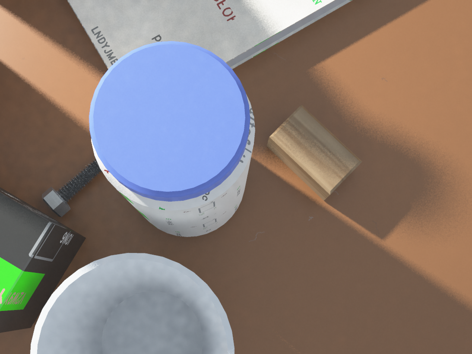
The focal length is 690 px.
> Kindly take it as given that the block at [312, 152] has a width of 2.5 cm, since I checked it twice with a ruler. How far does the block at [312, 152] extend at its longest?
3.7 cm.
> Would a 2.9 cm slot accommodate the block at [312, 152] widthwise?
Yes.
